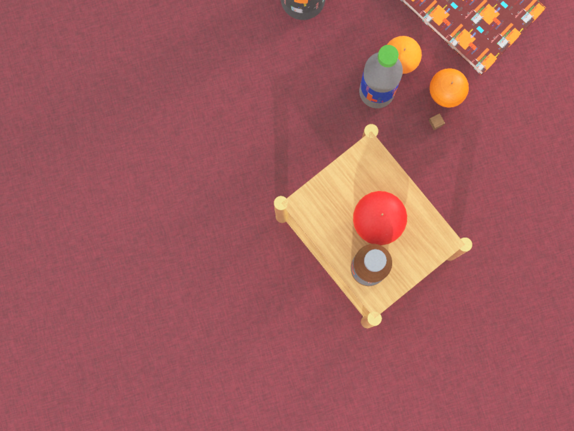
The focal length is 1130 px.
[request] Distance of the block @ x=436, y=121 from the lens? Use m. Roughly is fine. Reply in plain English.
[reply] The scene depth at the block @ x=436, y=121 is 1.9 m.
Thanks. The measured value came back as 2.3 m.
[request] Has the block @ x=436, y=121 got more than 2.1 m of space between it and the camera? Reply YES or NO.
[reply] YES
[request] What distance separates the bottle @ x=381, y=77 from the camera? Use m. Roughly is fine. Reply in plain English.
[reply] The distance between the lens and the bottle @ x=381, y=77 is 2.1 m.
